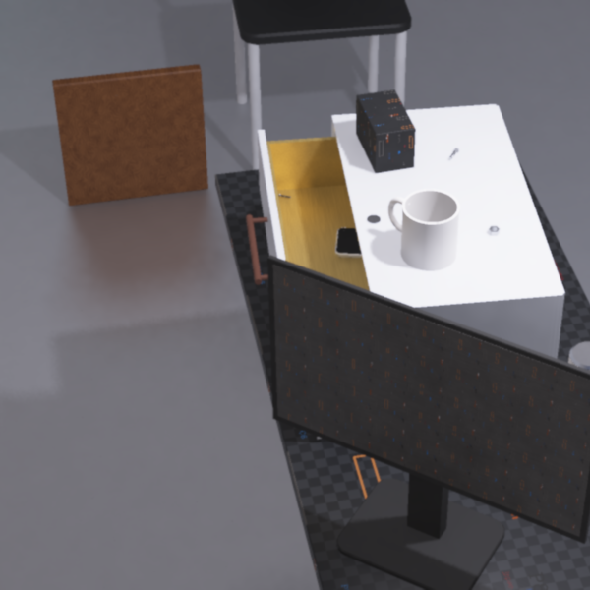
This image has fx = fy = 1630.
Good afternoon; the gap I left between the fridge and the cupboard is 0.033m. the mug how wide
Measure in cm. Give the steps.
Distance ~ 248.8 cm
Opposite edges: (398, 230), (457, 230)
Size in pixels = 457 - 398 = 59 px
Actual size = distance * size in pixels / focal length = 248.8 * 59 / 1630 = 9.0 cm
